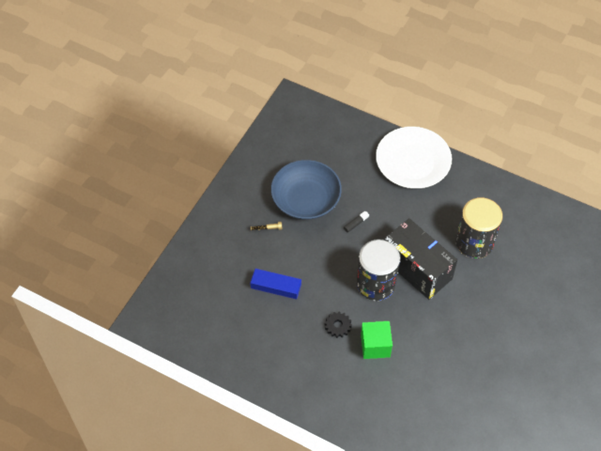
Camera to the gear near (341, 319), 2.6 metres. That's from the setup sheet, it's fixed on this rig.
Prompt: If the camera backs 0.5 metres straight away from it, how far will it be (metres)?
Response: It works out to 3.1 metres.

